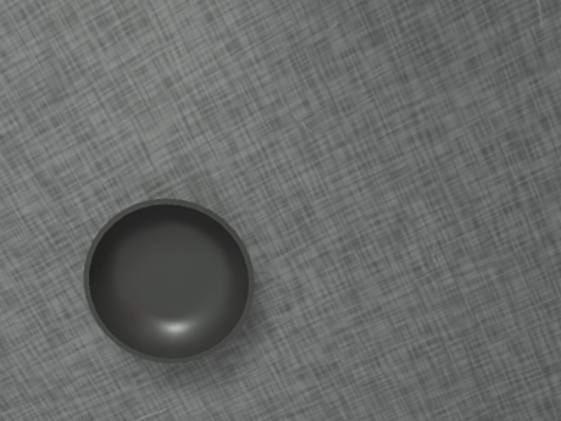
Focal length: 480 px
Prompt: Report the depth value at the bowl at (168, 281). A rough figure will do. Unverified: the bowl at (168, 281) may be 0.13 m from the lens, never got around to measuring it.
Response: 0.27 m

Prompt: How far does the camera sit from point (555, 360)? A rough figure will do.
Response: 0.31 m

